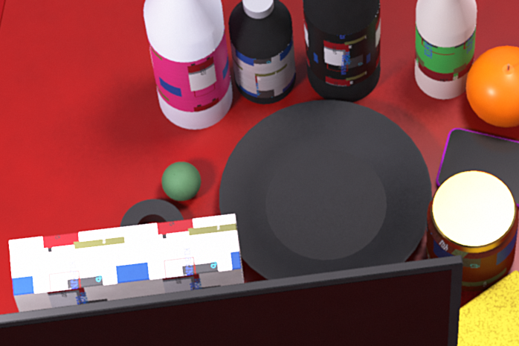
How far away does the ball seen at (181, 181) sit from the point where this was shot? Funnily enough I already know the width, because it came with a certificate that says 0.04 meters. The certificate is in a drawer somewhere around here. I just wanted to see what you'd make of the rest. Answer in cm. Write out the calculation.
Real span = 4.0 cm (your figure)
Opposite edges: (161, 181), (200, 181)
Span in the image = 200 - 161 = 39 px
Focal length: about 2690 px
Distance = focal length * real span / span in the image = 2690 * 4.0 / 39 = 275.9 cm
